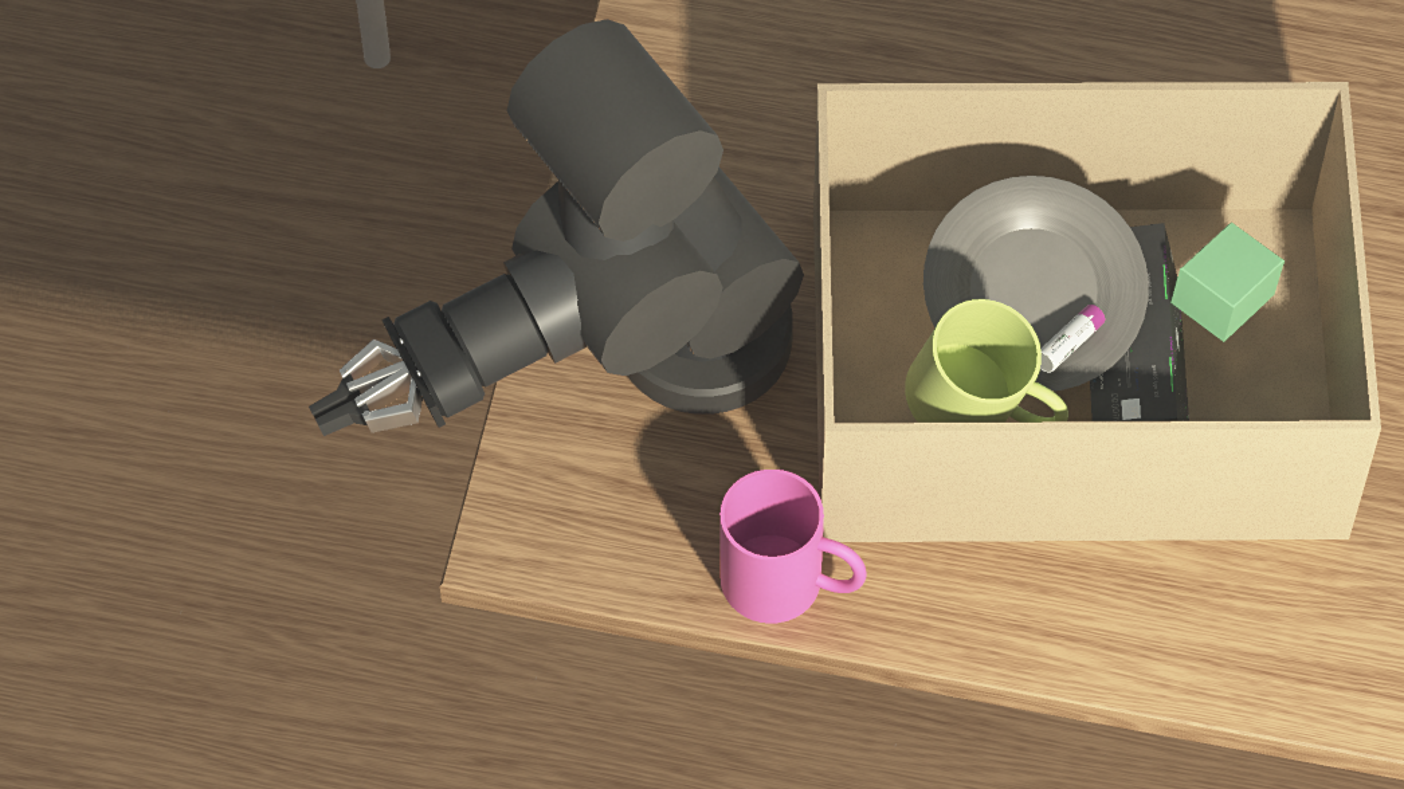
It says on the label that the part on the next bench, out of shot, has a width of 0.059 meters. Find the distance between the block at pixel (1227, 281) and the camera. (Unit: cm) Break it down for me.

Real size ≈ 7.6 cm
Edge pixels: (1191, 317), (1263, 245)
Size in pixels = √((1263 − 1191)² + (317 − 245)²) = 102 px
Focal length ≈ 4060 px
Depth = focal length × real size ÷ size in pixels = 4060 × 7.6 ÷ 102 = 302.5 cm
